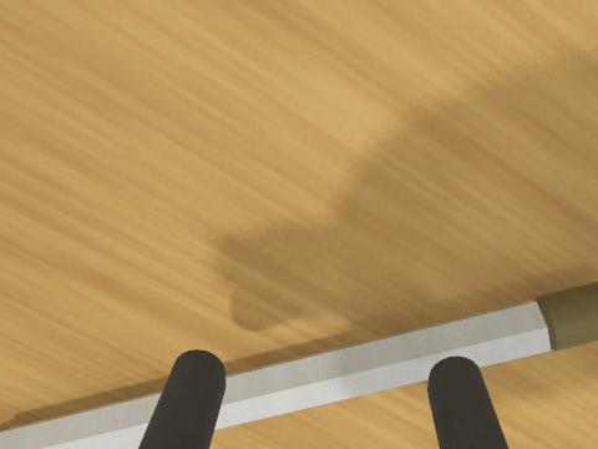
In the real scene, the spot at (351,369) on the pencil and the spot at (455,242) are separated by 2.7 cm, point to point.
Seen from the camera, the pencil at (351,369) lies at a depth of 9.8 cm.
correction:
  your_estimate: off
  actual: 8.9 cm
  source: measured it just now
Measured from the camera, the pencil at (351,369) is 8.9 cm away.
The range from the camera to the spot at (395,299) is 9.3 cm.
